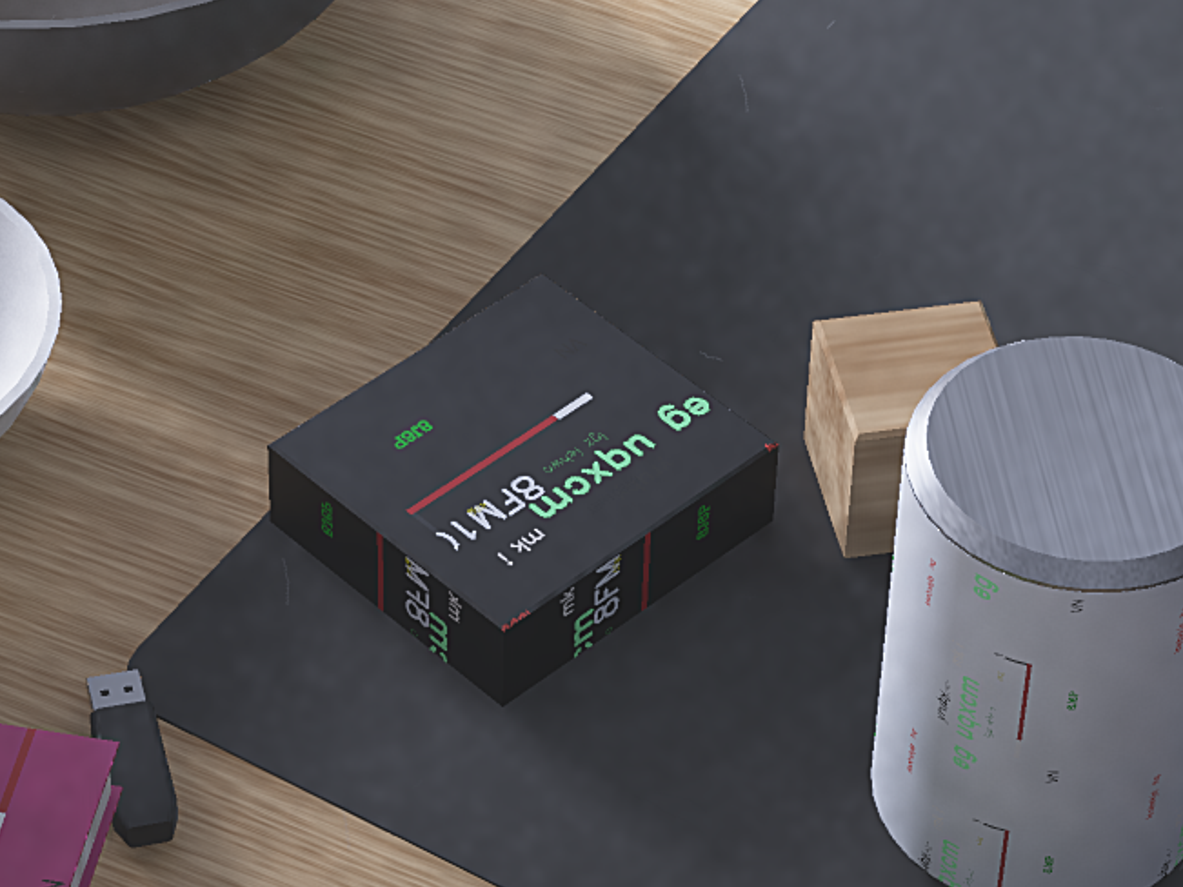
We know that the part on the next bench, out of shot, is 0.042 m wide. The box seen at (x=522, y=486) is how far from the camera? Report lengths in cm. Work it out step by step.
True span ~ 9.2 cm
Opposite edges: (360, 593), (680, 372)
Span in the image = sqrt((680 - 360)**2 + (593 - 372)**2) = 389 px
Focal length ~ 4590 px
Depth = focal length * true span / span in the image = 4590 * 9.2 / 389 = 108.6 cm
